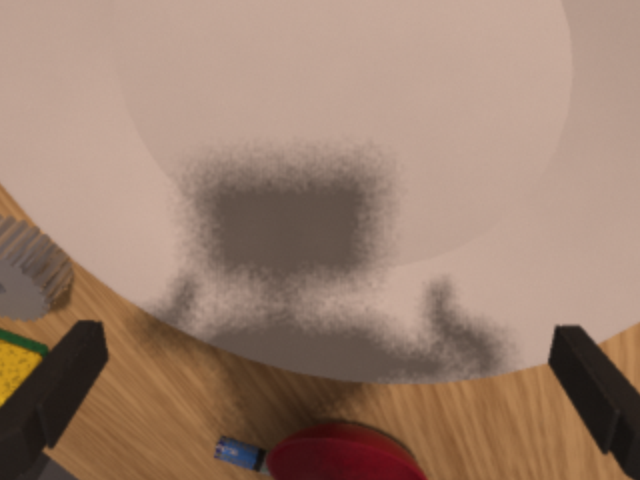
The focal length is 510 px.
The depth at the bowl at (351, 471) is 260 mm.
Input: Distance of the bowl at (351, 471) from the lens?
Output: 260 mm
